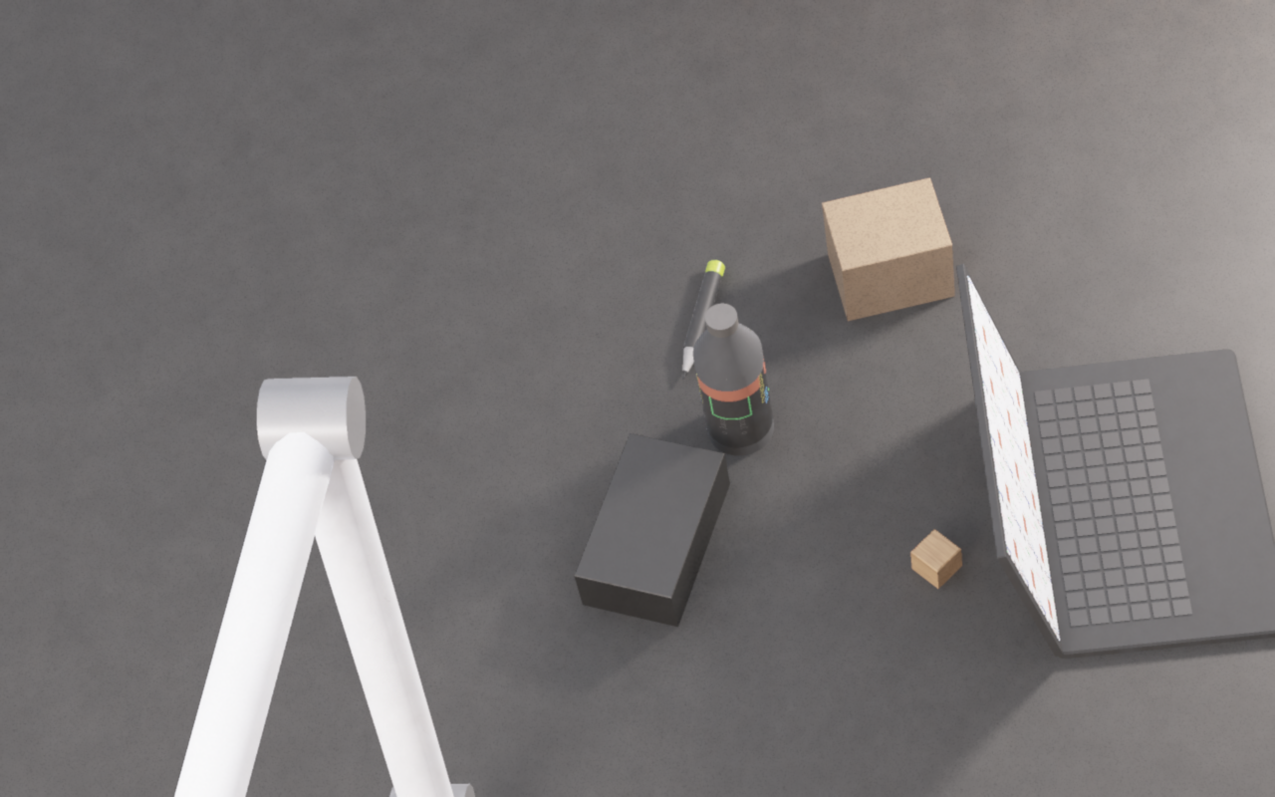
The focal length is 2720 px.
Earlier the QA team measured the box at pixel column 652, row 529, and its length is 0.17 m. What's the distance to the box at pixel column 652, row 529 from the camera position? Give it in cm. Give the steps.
Actual span = 17.0 cm (your figure)
Edges: (622, 613), (682, 444)
Span in the image = sqrt((682 - 622)^2 + (613 - 444)^2) = 179 px
Depth = focal length * actual span / span in the image = 2720 * 17.0 / 179 = 258.3 cm
